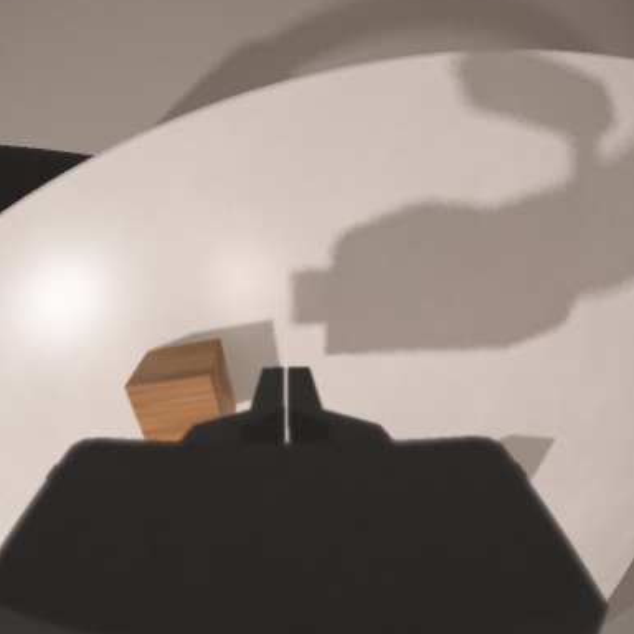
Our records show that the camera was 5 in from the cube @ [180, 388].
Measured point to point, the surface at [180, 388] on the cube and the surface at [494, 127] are 7 in apart.
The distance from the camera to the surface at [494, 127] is 6 in.
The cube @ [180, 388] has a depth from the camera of 5 in.
